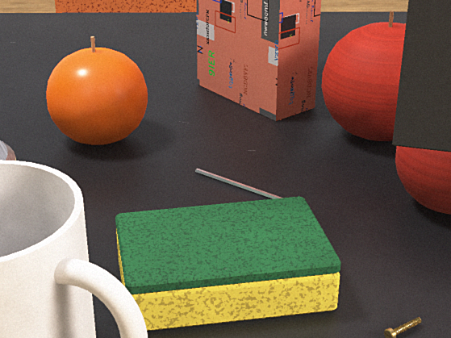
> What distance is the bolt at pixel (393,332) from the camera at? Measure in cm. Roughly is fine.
around 36 cm
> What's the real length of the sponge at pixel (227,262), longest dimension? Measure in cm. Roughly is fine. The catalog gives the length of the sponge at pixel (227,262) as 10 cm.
10 cm
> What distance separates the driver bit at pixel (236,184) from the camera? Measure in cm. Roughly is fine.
around 49 cm
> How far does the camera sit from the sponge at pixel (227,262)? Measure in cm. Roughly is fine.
around 37 cm
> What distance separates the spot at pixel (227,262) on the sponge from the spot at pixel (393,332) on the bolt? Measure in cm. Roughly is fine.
around 8 cm
